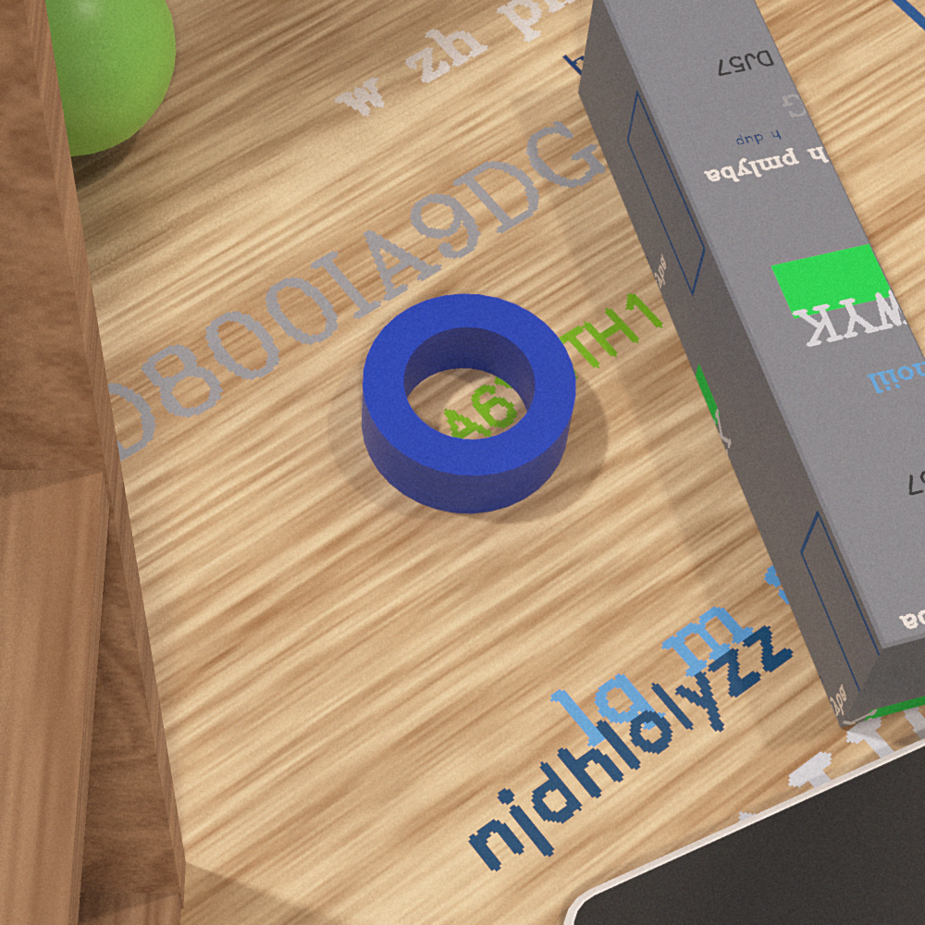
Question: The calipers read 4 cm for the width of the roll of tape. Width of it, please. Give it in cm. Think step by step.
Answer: Actual span ~ 4.0 cm (from the question)
So the width is 4.0 cm.
